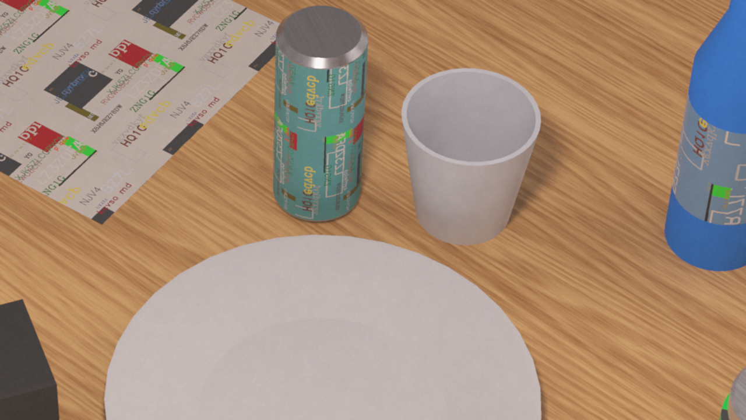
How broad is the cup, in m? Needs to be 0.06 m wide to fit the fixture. 0.08 m.
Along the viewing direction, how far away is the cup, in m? 1.58 m.
